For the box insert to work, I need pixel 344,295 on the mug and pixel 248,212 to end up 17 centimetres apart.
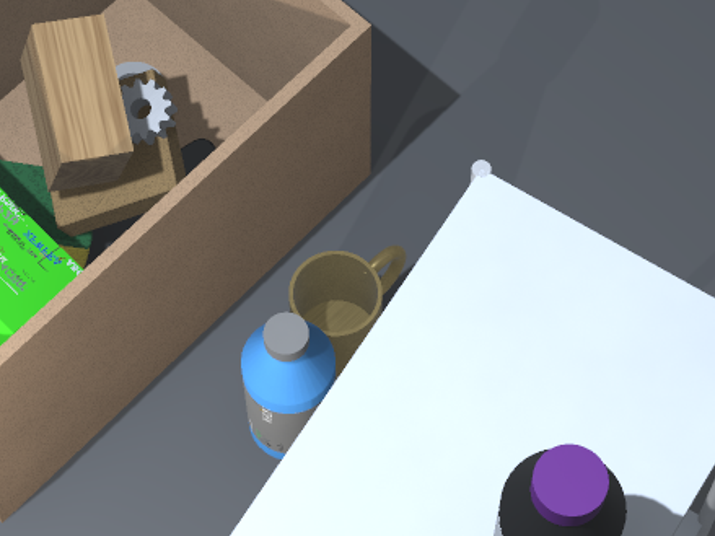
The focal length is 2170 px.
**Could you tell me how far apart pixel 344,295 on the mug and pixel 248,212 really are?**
12.5 centimetres

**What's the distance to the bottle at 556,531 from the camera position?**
86.7 centimetres

